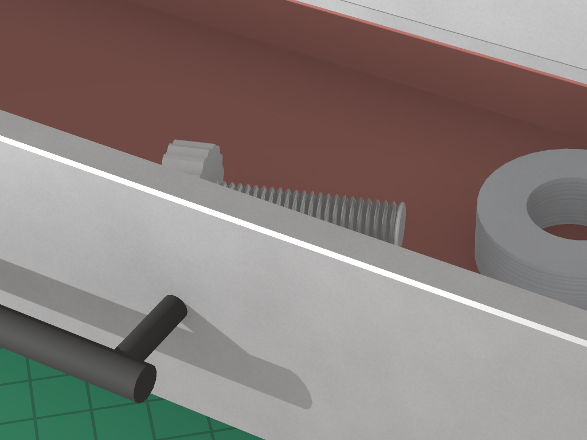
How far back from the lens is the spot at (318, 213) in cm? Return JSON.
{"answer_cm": 56}

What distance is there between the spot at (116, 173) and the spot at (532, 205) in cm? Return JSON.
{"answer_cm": 15.2}

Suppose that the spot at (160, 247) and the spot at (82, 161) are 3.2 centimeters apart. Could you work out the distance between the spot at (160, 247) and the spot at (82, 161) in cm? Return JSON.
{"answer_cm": 3.2}

